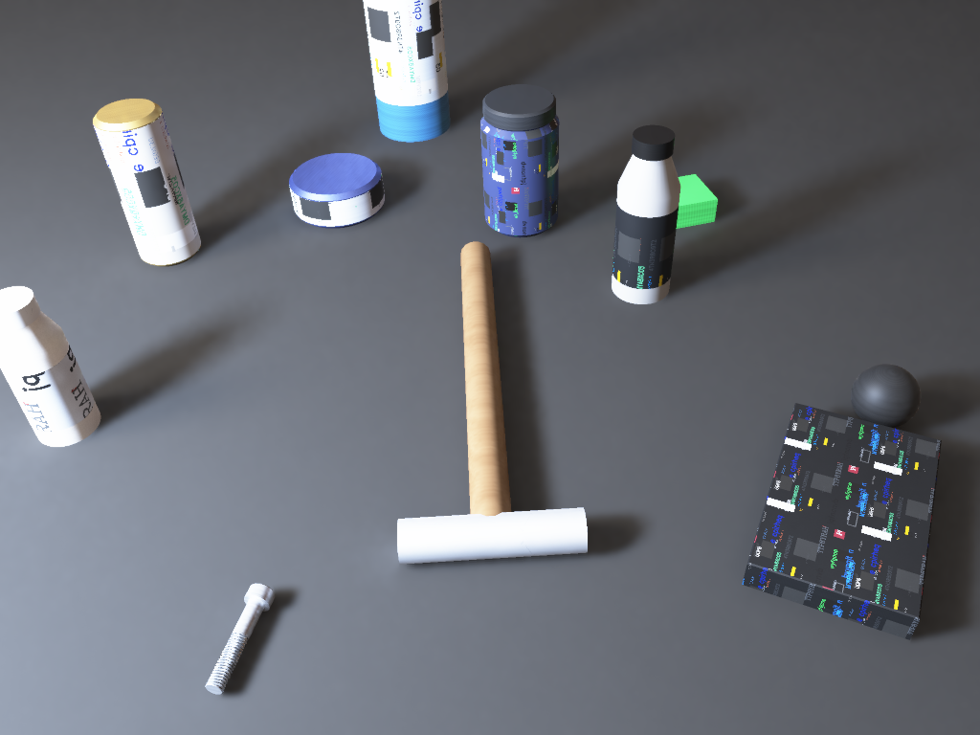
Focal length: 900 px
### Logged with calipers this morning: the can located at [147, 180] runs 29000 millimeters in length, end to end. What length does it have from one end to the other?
It looks closer to 140 millimeters, so I'd double-check that 29000 millimeters.

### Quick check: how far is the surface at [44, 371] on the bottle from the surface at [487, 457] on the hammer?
292 millimeters.

